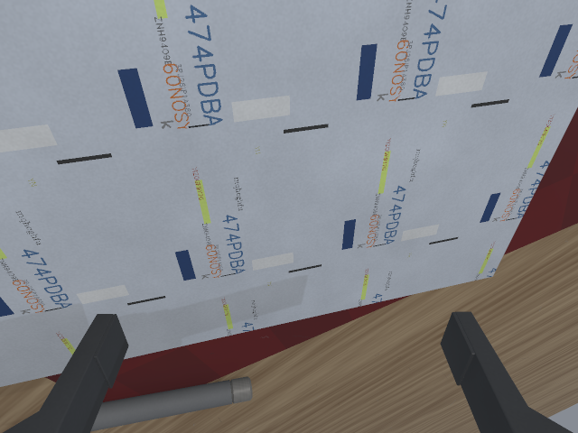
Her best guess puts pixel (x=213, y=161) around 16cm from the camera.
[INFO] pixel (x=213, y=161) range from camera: 11cm
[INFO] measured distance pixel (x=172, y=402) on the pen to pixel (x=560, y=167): 19cm
